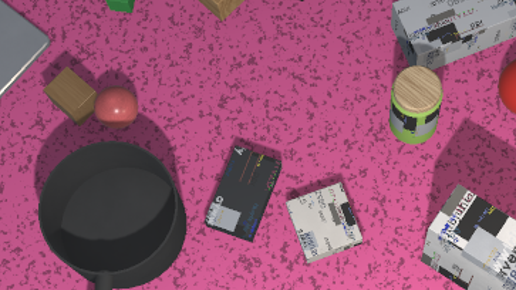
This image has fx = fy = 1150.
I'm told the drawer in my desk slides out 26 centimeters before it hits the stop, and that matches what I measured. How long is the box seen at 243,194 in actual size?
Roughly 11 centimeters at its longest.
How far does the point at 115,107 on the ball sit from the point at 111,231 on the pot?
About 16 centimeters apart.
